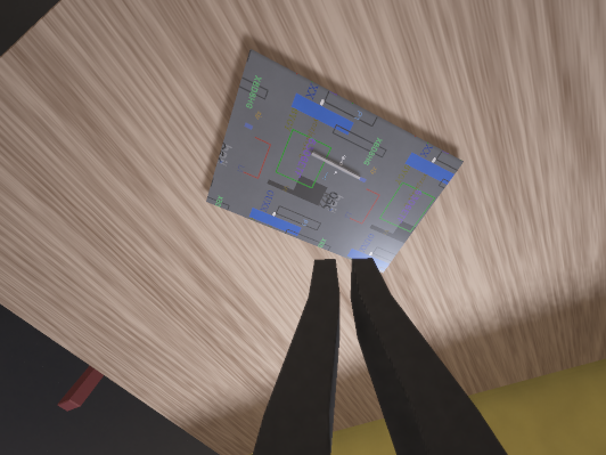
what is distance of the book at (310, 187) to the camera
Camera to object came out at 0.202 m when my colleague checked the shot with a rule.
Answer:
0.202 m
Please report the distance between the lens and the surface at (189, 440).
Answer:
1.444 m
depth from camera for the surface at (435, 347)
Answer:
0.29 m
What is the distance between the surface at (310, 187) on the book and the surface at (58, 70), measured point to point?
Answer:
0.187 m
